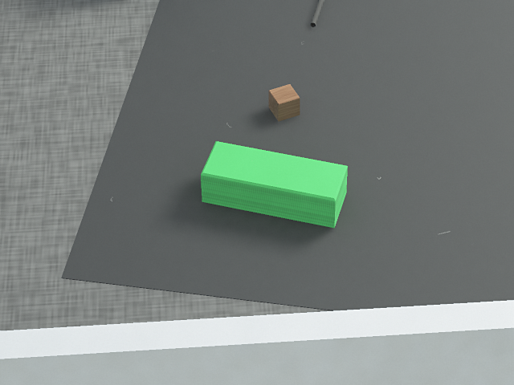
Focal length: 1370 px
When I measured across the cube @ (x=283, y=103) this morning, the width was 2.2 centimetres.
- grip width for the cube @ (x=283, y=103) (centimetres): 2.2
